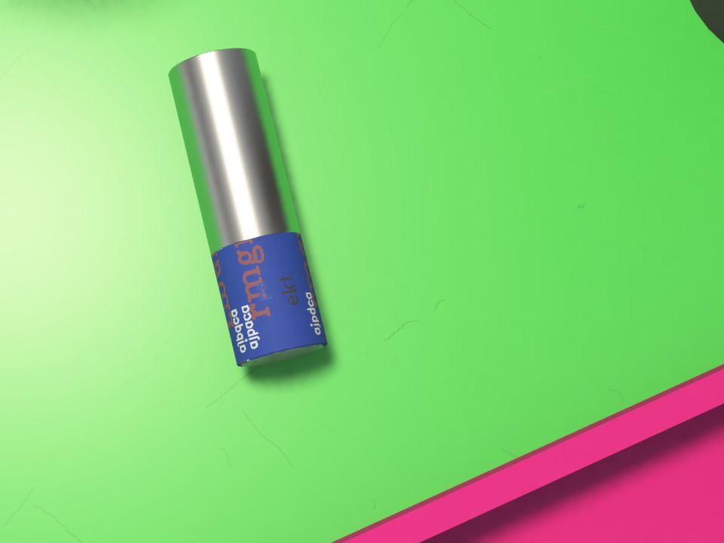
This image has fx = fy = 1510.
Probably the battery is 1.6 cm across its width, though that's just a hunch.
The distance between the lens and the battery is 33.5 cm.
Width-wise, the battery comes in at 2 cm.
